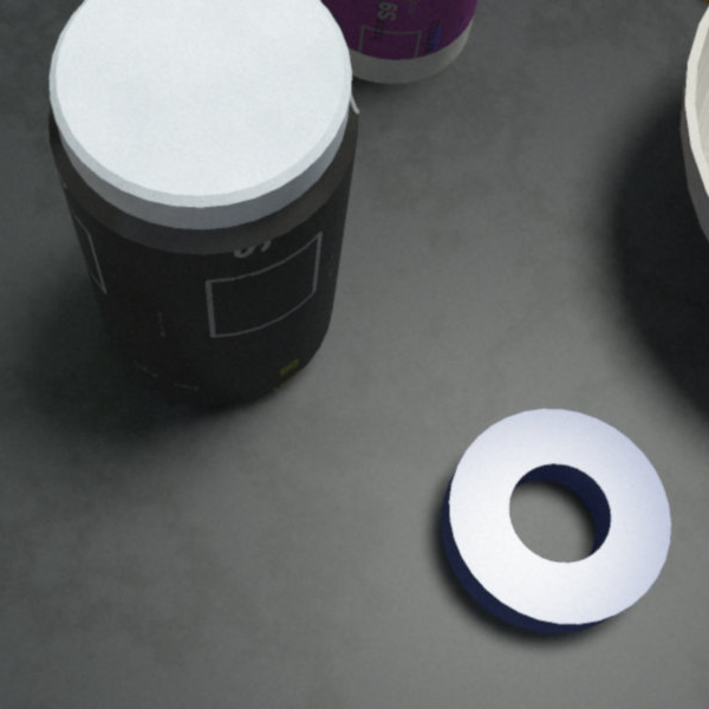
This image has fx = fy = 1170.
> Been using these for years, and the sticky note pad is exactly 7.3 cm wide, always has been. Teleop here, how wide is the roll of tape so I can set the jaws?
~6.8 cm
